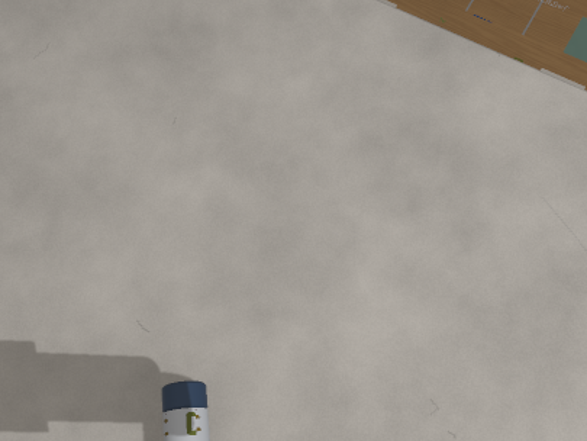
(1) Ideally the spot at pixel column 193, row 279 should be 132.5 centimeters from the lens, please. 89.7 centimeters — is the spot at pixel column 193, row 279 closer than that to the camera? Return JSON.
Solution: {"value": true}
